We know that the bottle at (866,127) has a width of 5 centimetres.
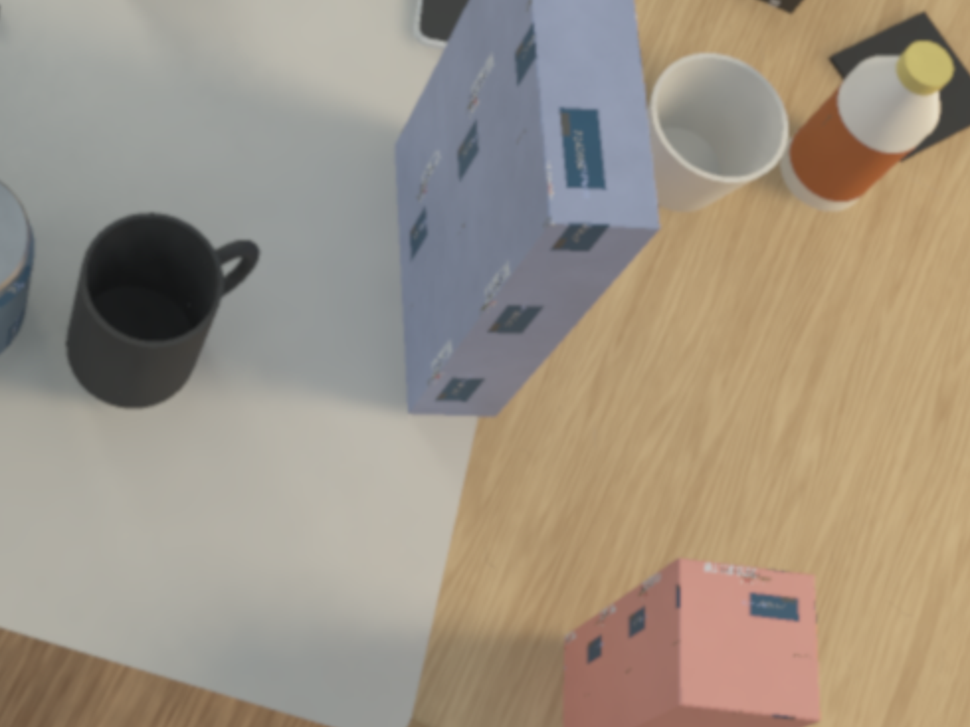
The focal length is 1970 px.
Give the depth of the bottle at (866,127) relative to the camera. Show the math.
Real span = 5.0 cm (as stated)
Opposite edges: (835, 89), (902, 156)
Span in pixels = sqrt((902 - 835)^2 + (156 - 89)^2) = 95 px
Distance from the camera = focal length * real span / span in pixels = 1970 * 5.0 / 95 = 103.7 cm
